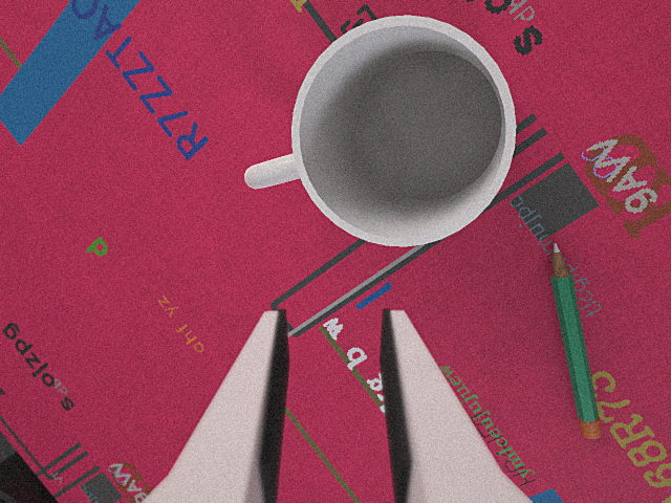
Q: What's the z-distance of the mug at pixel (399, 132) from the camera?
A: 0.248 m
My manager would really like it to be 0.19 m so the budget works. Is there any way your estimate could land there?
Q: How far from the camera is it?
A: 0.248 m
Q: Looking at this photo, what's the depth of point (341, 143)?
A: 0.23 m
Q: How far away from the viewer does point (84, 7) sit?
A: 0.282 m
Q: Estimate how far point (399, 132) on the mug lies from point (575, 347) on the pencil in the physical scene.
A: 0.134 m
